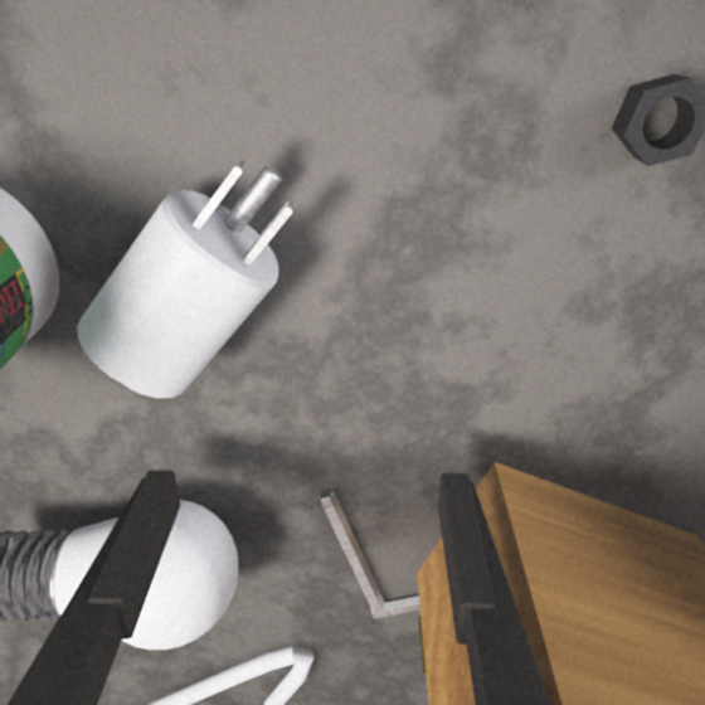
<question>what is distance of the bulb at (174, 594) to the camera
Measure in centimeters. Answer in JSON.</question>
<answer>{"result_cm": 16.6}</answer>
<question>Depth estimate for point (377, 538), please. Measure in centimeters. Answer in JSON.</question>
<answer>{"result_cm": 20.6}</answer>
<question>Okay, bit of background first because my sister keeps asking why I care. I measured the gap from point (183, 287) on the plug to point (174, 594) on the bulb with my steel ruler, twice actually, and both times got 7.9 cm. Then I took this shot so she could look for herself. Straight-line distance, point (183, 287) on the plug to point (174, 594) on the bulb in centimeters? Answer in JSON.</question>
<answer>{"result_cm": 7.9}</answer>
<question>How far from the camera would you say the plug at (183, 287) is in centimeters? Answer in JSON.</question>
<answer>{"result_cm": 11.9}</answer>
